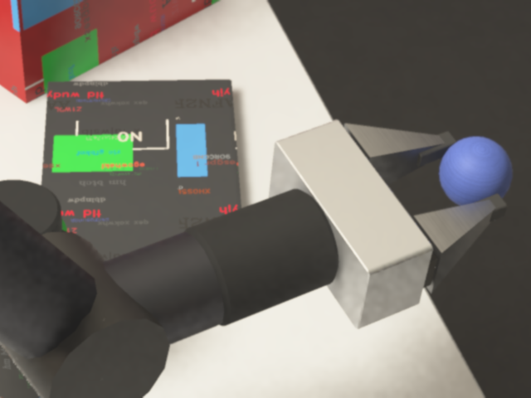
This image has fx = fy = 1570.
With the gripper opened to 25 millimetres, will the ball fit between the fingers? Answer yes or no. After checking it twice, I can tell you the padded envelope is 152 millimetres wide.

no

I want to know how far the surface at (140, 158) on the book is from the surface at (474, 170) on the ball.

about 333 millimetres

